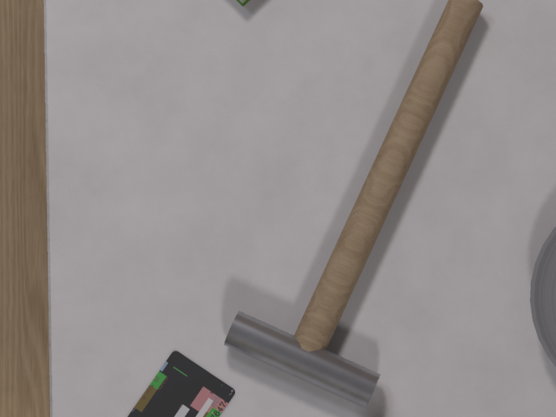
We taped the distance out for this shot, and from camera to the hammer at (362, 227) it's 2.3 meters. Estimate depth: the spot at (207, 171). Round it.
2.3 meters.
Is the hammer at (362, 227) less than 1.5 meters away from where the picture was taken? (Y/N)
N.
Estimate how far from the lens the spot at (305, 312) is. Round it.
2.3 meters.
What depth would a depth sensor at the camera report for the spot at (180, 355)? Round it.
2.3 meters.
